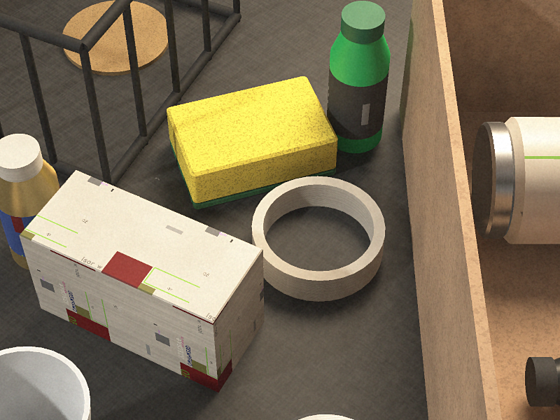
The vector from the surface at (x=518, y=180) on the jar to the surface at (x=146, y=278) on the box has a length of 24.7 centimeters.
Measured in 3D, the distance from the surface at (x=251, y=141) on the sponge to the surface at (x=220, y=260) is 14.3 centimeters.
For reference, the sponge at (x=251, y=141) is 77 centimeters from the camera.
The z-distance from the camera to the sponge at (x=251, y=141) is 77 centimeters.
